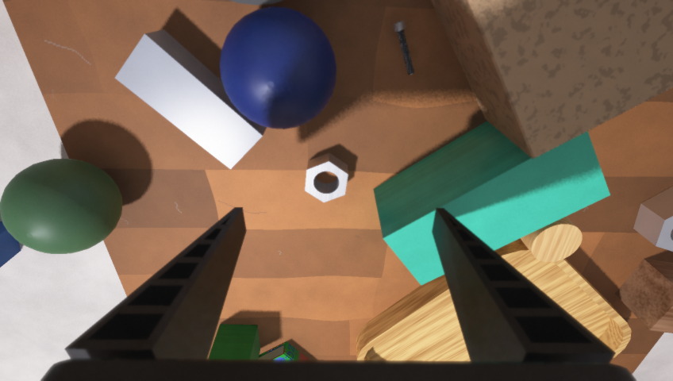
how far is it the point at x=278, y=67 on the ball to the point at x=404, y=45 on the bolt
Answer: Around 7.9 cm
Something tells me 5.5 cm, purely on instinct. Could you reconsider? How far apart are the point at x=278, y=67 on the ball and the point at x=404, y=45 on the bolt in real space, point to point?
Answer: Around 7.9 cm
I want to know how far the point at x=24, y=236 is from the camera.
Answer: Around 17.9 cm
